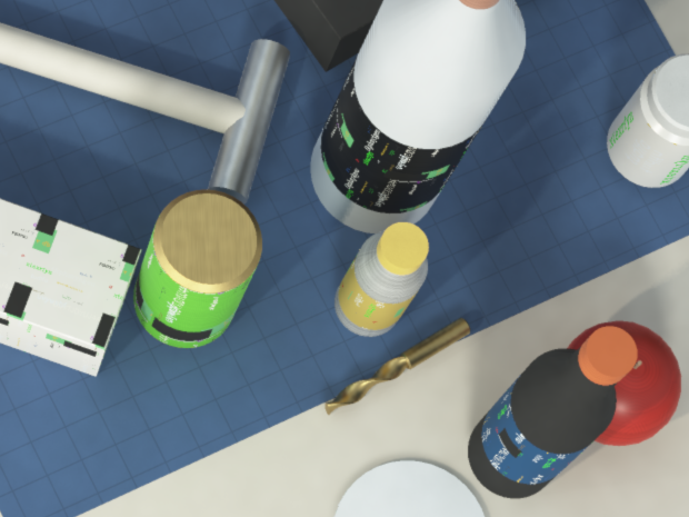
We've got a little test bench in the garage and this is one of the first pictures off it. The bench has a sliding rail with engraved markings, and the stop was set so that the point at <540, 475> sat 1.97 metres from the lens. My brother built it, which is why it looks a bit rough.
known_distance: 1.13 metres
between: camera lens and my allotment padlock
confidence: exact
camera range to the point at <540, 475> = 1.97 metres
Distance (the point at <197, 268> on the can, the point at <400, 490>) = 0.27 metres
